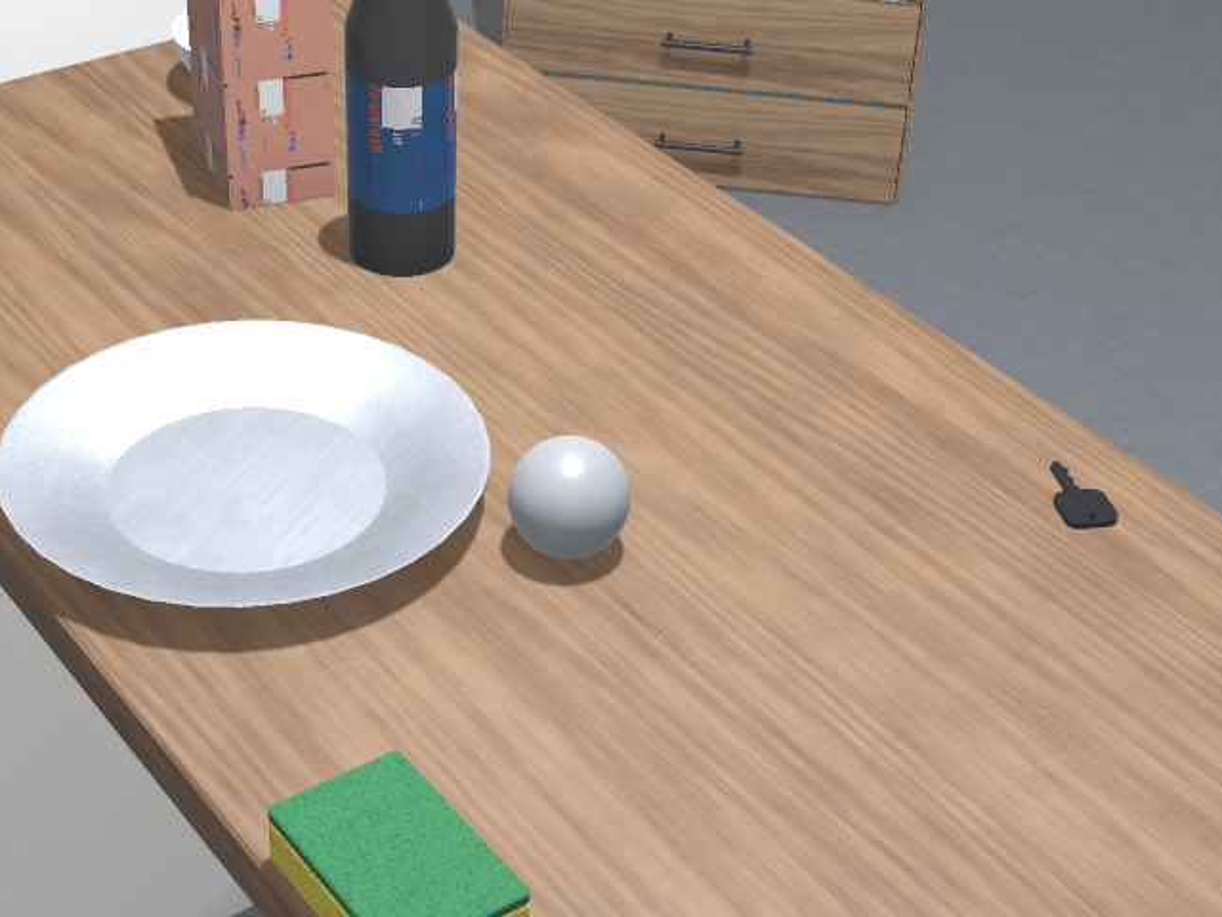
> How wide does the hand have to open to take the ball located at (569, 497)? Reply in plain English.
Width-wise, the ball located at (569, 497) comes in at 0.054 metres.
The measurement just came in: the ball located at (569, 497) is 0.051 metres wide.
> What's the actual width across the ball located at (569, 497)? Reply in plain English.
Measured across, the ball located at (569, 497) comes to 0.051 metres.
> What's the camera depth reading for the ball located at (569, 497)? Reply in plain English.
The distance from the camera to the ball located at (569, 497) is 0.935 metres.
